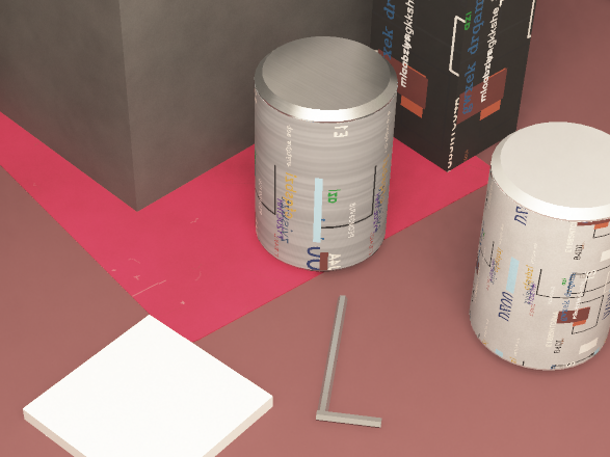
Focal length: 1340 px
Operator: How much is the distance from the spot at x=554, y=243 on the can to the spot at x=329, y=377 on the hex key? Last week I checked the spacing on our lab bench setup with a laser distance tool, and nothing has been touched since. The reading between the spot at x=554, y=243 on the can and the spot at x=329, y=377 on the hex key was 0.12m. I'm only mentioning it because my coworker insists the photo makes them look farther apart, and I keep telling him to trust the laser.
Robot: 0.12m
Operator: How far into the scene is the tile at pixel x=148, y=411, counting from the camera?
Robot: 0.58m
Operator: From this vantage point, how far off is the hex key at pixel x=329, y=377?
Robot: 0.6m
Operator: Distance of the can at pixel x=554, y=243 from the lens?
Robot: 0.56m
